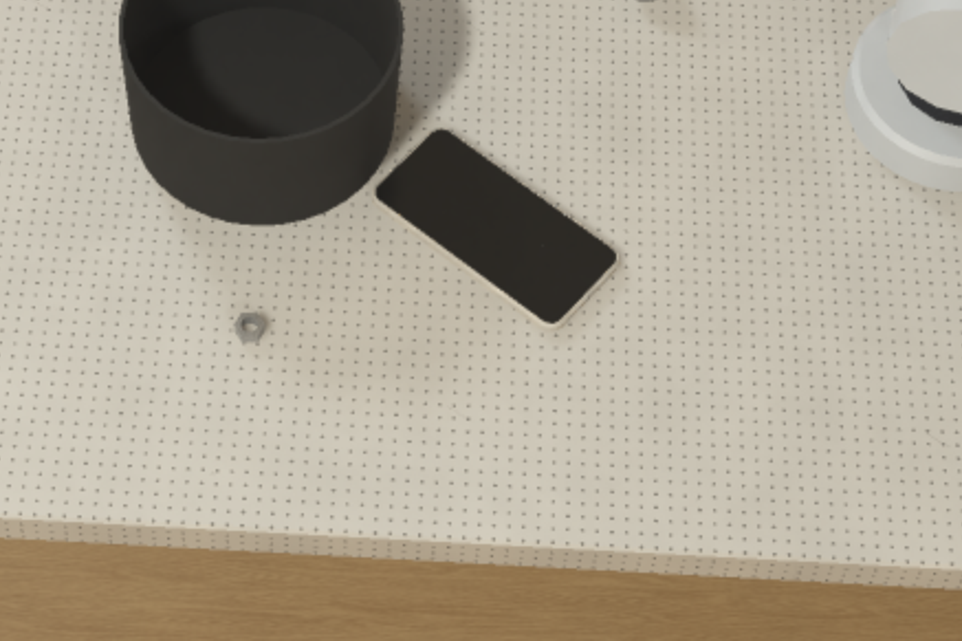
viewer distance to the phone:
1.65 m.
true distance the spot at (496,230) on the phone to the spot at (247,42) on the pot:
0.21 m.
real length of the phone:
0.15 m.
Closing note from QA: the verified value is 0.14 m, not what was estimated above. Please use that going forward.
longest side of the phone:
0.14 m.
